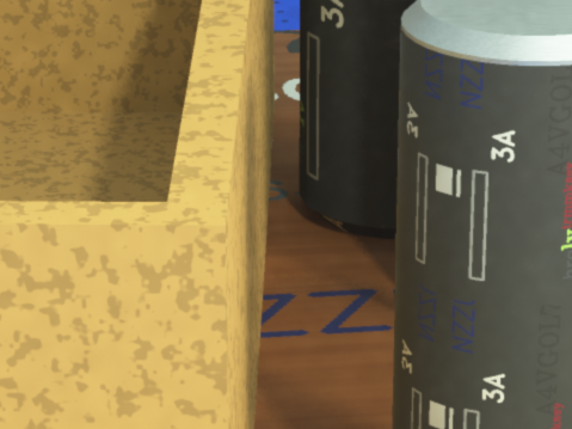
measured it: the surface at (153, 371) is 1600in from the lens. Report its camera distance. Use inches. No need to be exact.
Roughly 16in. The 1600in figure must have the wrong number or unit.
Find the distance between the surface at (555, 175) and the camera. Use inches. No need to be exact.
That's 19in.
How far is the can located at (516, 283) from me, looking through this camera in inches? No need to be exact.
19in from the camera.
